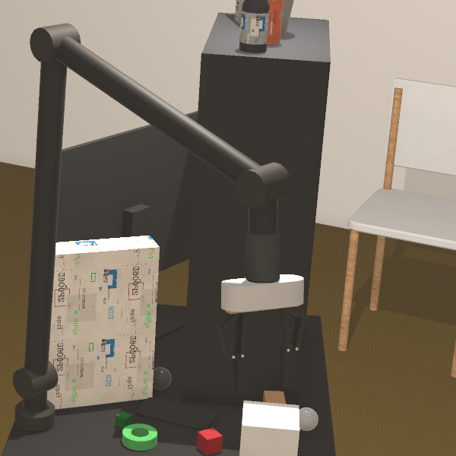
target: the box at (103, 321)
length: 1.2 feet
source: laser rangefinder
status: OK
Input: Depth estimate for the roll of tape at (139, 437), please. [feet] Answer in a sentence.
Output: The camera is 8.3 feet from the roll of tape at (139, 437).
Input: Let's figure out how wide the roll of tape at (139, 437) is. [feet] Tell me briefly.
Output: 0.2 feet wide.
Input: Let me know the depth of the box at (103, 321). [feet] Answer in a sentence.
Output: It's 8.6 feet away.
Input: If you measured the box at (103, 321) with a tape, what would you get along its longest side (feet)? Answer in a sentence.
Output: That's given as 1.2 feet.
